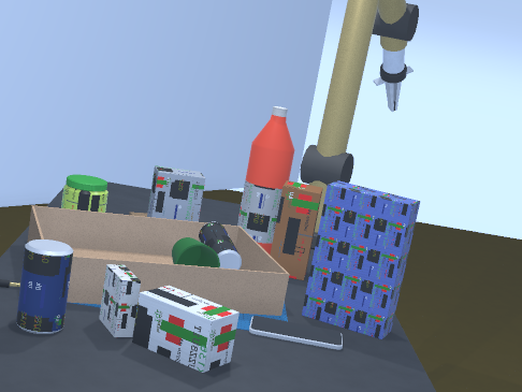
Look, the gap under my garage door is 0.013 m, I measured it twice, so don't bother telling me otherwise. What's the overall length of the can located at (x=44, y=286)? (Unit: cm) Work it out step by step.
Distance ≈ 128.1 cm
Edges: (38, 333), (50, 240)
Span in pixels = √((50 - 38)² + (333 - 240)²) = 94 px
Focal length ≈ 910 px
Actual span = distance · span in pixels / focal length = 128.1 · 94 / 910 = 13.2 cm
